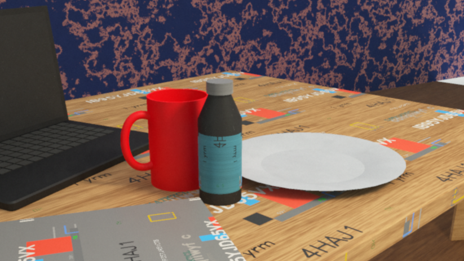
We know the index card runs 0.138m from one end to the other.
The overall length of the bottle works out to 0.144m.
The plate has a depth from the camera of 0.788m.
